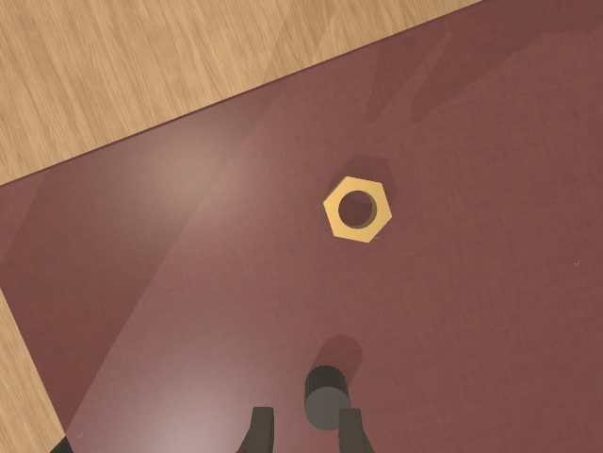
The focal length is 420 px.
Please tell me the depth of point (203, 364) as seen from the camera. Point (203, 364) sits about 251 millimetres away.
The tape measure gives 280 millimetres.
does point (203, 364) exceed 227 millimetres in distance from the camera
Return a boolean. true
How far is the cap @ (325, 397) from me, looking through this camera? Depth: 250 millimetres.
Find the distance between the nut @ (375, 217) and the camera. It's 249 millimetres away.
